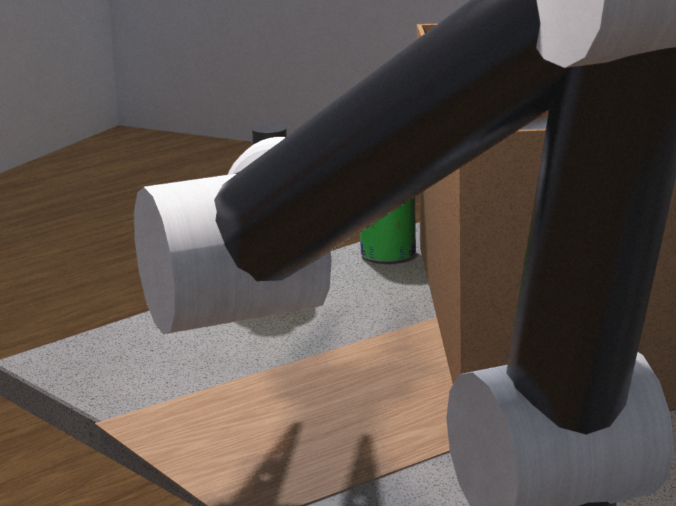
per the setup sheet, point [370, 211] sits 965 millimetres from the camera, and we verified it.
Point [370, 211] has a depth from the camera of 965 millimetres.
